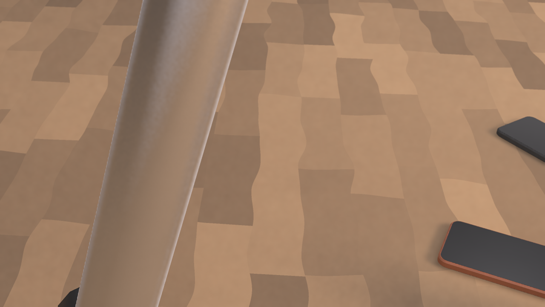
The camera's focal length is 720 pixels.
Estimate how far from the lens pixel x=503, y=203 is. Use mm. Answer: 787
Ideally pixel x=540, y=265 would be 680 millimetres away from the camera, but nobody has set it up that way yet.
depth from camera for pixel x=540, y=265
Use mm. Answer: 690
